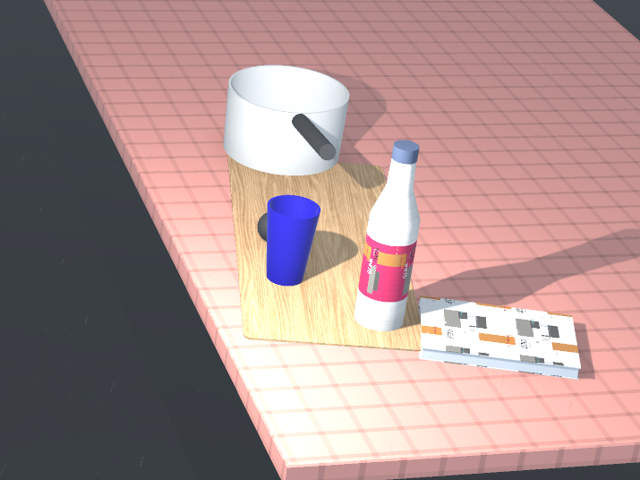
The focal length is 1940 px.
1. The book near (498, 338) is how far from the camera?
2.31 m
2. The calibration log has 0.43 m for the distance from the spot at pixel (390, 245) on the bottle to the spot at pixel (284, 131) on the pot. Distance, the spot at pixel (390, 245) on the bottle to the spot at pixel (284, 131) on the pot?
0.43 m
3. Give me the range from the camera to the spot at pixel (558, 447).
2.16 m
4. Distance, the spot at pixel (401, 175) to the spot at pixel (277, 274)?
0.24 m
